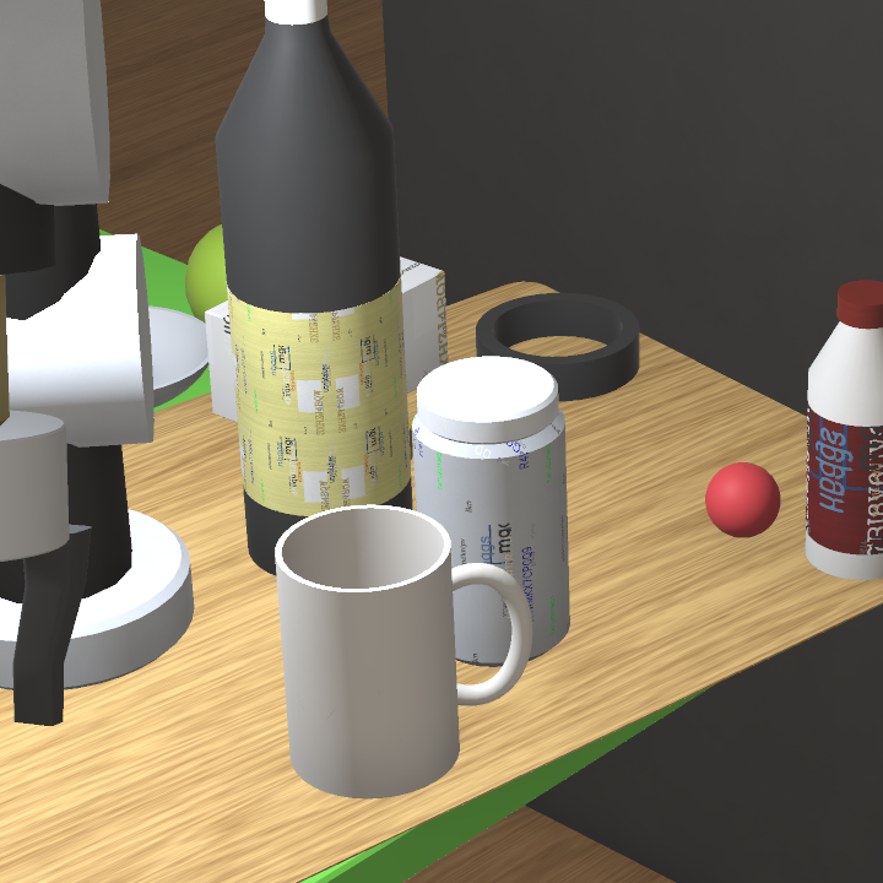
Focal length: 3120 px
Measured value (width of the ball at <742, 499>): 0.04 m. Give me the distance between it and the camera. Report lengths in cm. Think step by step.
Physical span ≈ 4.0 cm, as given
Endpoints: (716, 473), (769, 526)
Span in pixels = √((769 - 716)² + (526 - 473)²) = 75 px
Depth = focal length × physical span / span in pixels = 3120 × 4.0 / 75 = 166.4 cm
